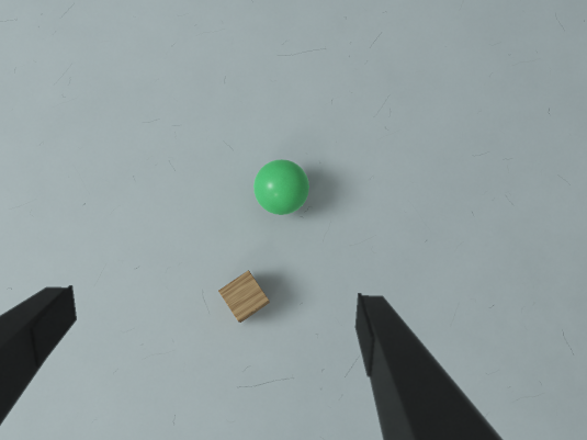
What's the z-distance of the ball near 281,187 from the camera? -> Its depth is about 334 mm.
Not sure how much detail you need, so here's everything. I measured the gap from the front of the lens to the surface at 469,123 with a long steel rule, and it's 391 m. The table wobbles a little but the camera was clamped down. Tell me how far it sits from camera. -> It looks closer to 391 mm, so I'd double-check that 391 m.
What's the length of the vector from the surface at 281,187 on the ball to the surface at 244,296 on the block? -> Looks like 78 mm.
